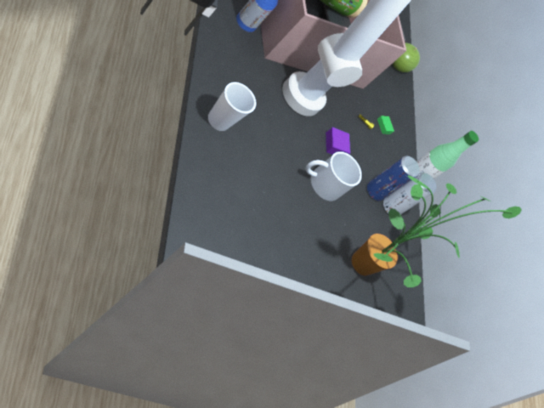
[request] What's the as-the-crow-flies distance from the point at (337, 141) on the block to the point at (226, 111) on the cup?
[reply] Around 0.33m
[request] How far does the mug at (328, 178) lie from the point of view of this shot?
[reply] Around 1.75m
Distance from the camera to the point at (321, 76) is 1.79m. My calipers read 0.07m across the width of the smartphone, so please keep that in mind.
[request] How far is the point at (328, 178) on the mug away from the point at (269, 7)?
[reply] Around 0.43m
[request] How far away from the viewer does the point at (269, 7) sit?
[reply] Around 1.83m
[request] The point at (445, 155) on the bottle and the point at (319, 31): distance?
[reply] Around 0.41m
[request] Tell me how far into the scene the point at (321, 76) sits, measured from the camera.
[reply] 1.79m
